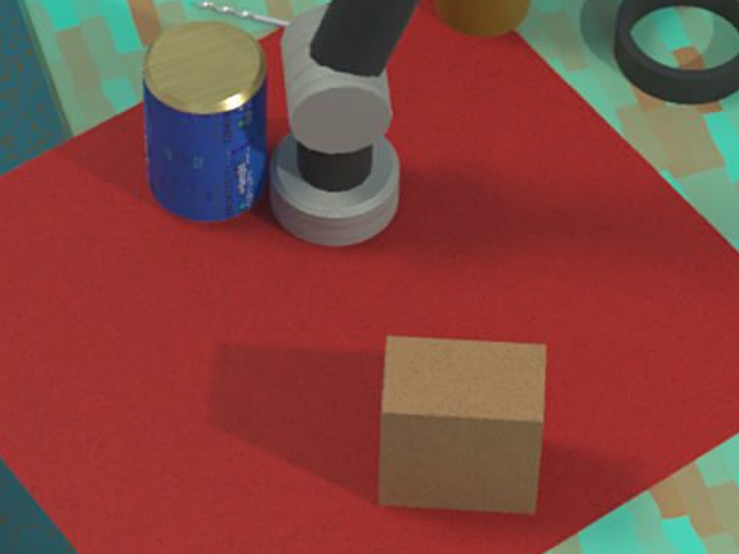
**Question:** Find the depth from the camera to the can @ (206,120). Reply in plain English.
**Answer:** That's 6.8 ft.

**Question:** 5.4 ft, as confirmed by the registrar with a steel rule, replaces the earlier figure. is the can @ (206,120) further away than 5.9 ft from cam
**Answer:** no

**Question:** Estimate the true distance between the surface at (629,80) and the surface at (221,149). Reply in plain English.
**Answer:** 0.7 ft

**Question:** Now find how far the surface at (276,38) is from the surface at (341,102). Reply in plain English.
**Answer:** It comes to 0.6 ft.

